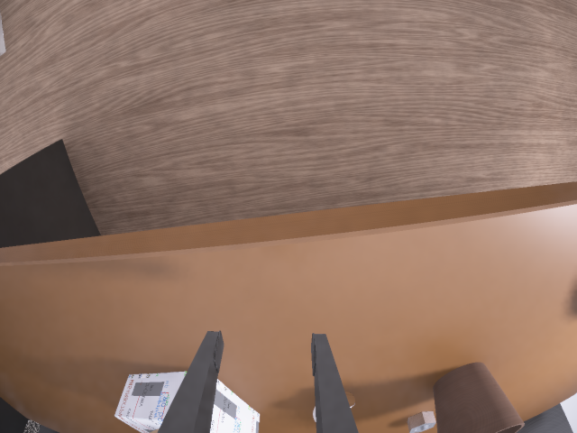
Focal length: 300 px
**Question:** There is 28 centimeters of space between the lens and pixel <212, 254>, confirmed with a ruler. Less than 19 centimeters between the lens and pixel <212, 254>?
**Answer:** no

